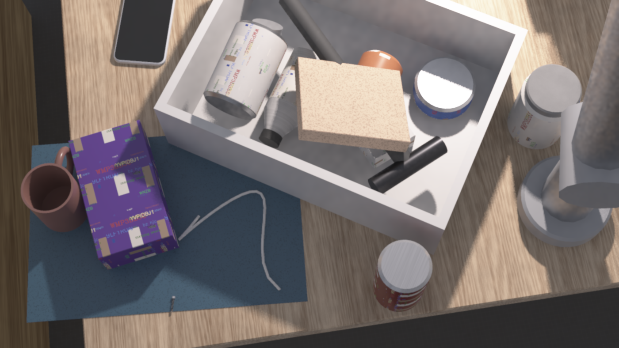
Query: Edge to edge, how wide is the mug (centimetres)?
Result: ~7.5 cm
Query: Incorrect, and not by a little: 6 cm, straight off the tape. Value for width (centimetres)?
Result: 6 cm
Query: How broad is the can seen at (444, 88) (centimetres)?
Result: ~6.7 cm
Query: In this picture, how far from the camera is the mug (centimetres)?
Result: ~102.2 cm
